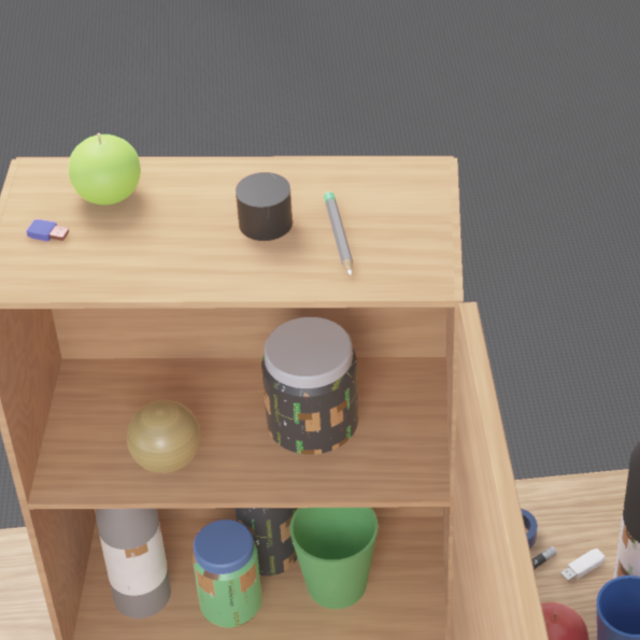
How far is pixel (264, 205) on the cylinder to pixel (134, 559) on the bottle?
0.47 m

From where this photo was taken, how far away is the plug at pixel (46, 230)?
1.28 m

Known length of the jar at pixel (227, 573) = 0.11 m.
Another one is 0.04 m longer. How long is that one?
0.15 m

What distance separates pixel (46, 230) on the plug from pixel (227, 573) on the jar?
0.42 m

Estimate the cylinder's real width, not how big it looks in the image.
0.04 m

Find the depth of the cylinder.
1.2 m

